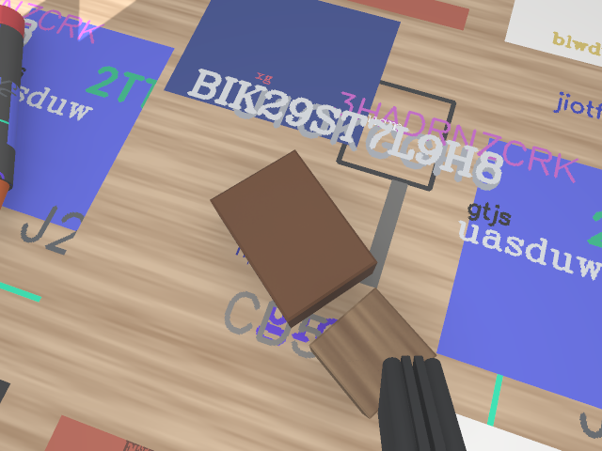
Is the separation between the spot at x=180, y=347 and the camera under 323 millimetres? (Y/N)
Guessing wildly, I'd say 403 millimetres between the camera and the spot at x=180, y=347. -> Y
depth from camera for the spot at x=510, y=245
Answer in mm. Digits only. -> 210
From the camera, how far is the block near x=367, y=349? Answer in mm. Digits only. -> 166
